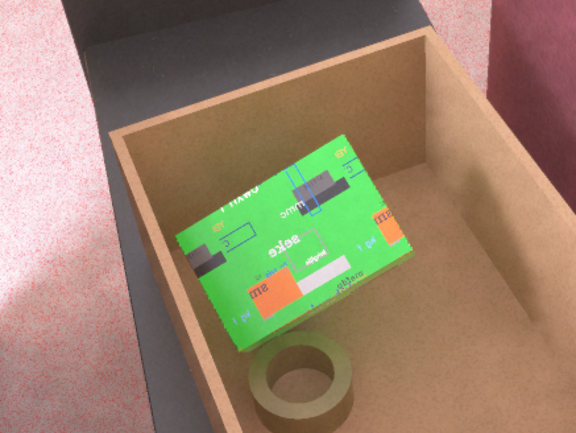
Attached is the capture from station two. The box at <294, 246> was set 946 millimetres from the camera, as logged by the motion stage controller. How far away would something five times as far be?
It works out to 4730 millimetres.

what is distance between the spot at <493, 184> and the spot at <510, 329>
Straight line: 136 millimetres.

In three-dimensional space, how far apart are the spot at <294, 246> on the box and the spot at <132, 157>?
180 millimetres

